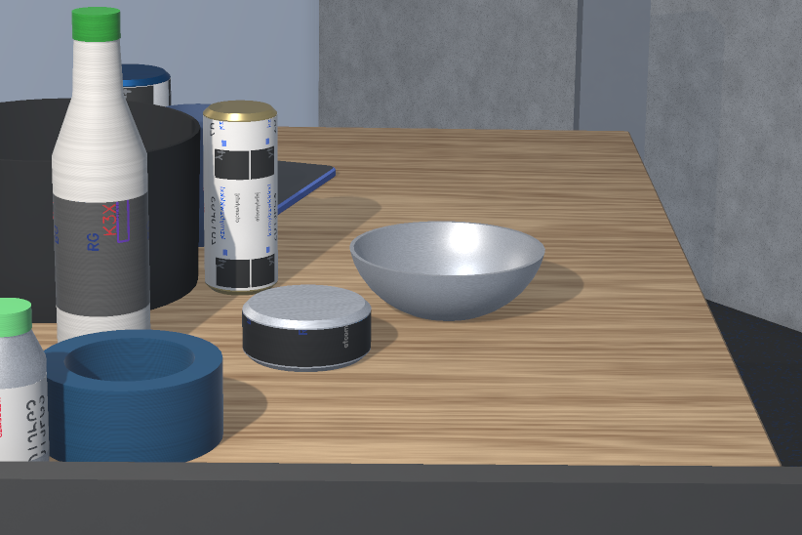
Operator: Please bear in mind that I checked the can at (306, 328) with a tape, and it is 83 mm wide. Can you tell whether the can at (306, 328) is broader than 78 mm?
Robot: yes
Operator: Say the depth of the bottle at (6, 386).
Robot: It's 1131 mm away.
